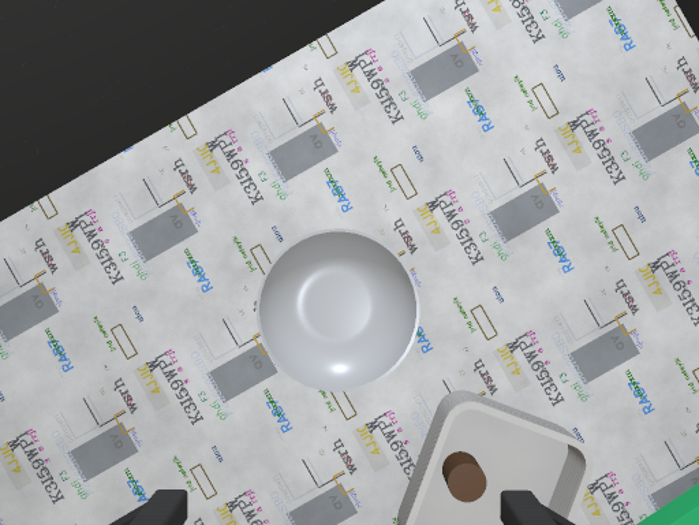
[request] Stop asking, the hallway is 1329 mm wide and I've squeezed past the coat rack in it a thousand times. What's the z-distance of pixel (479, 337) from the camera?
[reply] It's roughly 407 mm from the lens.
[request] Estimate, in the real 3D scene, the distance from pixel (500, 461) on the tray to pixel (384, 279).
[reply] Straight line: 214 mm.
